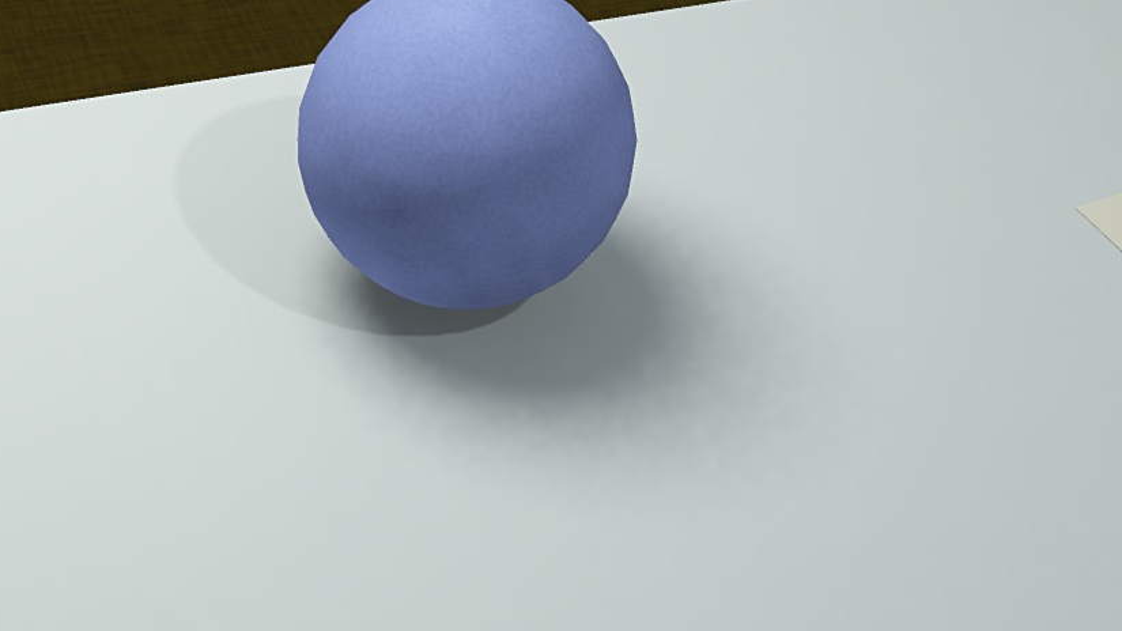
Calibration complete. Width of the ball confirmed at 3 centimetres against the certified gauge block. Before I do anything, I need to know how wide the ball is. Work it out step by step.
Real size ≈ 3.0 cm (your figure)
No estimate is needed, so the answer is 3.0 cm.
